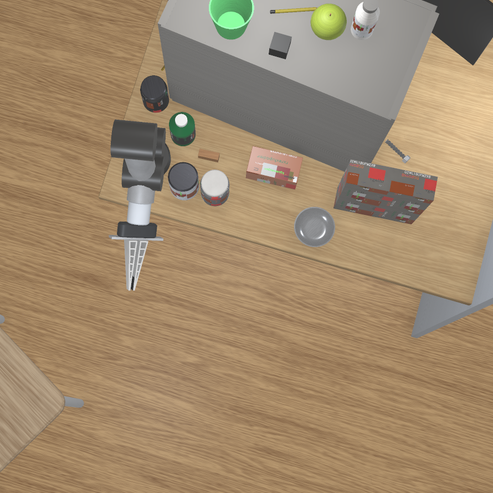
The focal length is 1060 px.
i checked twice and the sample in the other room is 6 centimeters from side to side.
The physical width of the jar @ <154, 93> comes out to 6 centimeters.
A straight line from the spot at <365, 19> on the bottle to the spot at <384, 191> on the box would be 45 centimeters long.
